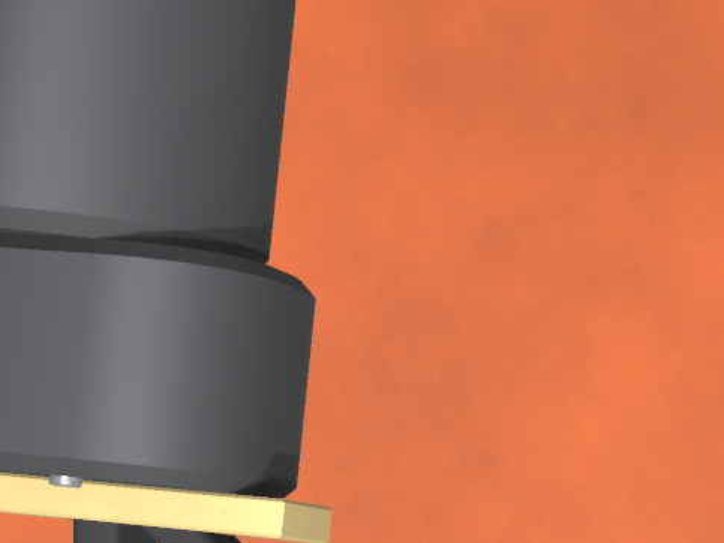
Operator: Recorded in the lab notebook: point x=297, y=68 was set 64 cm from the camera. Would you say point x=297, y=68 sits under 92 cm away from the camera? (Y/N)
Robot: Y
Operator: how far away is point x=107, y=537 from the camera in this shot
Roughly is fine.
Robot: about 35 cm
